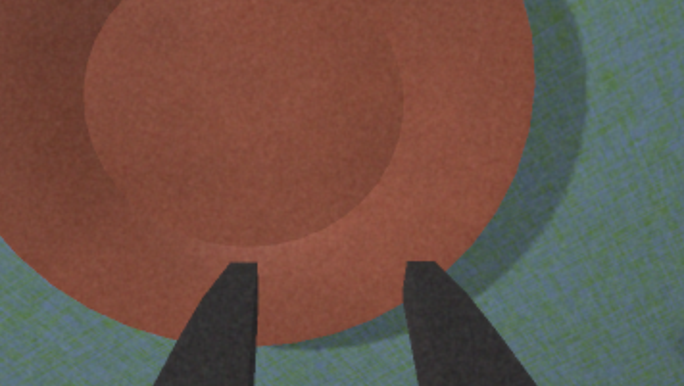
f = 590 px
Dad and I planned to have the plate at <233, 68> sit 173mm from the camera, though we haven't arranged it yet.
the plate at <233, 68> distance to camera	224mm
